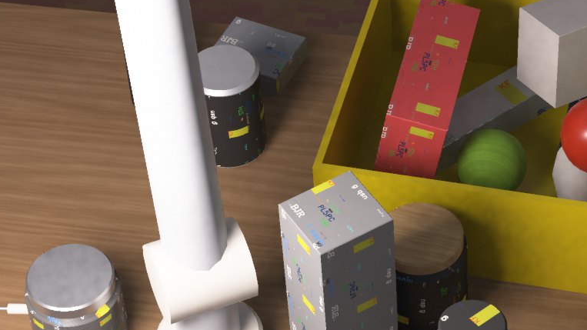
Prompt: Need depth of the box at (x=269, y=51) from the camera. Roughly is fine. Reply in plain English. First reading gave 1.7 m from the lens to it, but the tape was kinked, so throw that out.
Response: Estimated at 2.2 m.

